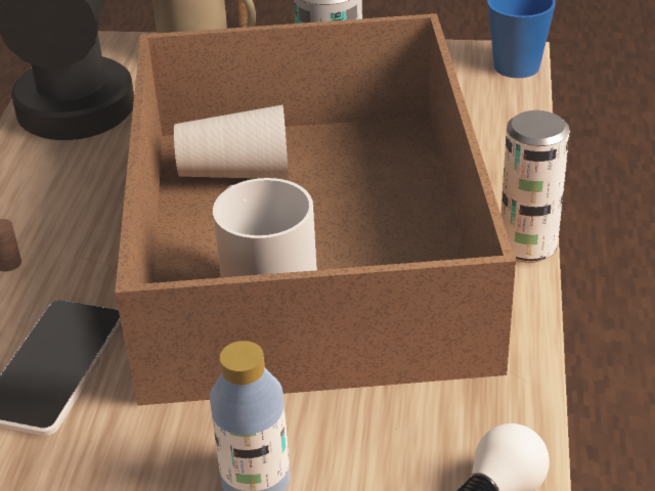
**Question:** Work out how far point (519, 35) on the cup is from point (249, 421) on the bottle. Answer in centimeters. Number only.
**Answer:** 64.3

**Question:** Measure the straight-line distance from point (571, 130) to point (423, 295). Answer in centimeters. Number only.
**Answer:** 155.1

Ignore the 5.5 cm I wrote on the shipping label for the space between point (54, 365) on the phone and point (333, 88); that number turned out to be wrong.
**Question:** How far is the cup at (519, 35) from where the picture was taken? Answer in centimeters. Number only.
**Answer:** 129

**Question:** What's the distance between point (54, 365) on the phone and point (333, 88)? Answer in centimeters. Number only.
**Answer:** 43.5

